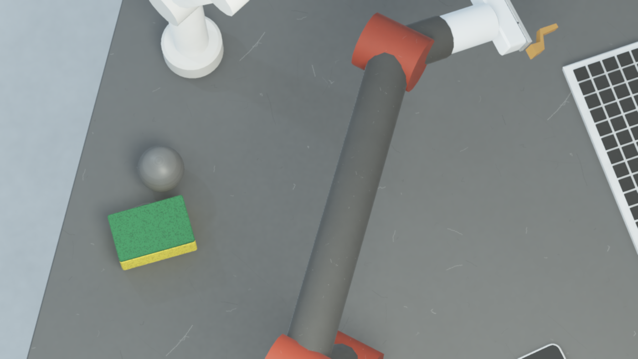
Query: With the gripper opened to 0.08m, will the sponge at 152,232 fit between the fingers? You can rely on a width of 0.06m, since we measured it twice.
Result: Yes.
